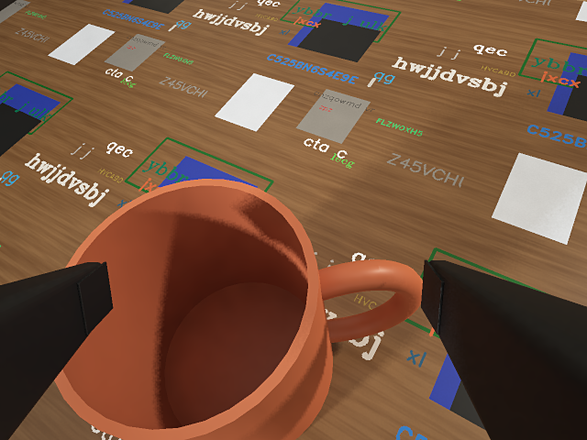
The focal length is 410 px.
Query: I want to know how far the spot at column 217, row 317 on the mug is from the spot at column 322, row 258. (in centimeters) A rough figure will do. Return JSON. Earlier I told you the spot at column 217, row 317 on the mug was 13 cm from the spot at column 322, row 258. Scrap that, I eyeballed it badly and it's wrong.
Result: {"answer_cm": 6}
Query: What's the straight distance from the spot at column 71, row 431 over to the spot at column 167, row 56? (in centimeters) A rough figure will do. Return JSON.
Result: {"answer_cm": 28}
